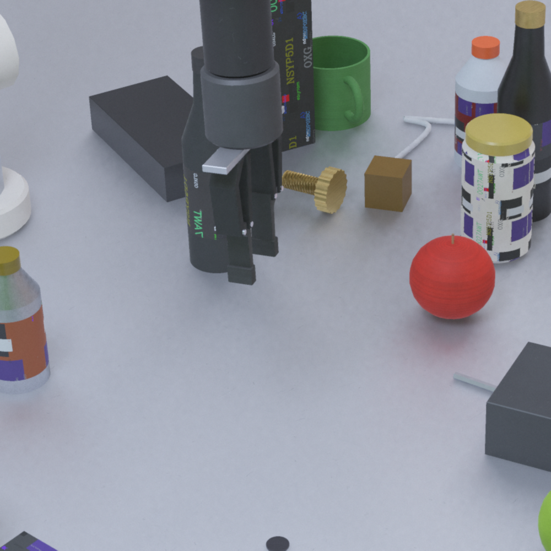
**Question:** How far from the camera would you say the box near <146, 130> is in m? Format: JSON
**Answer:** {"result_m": 2.09}

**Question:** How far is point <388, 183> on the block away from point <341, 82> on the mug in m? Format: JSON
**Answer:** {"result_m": 0.19}

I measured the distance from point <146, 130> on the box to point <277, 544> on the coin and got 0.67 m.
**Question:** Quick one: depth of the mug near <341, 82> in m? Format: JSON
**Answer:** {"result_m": 2.13}

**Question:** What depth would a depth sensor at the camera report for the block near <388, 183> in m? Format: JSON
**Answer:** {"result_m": 1.99}

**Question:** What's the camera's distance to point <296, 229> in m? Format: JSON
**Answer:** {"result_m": 1.98}

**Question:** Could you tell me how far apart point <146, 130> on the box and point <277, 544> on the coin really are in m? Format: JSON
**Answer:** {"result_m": 0.67}

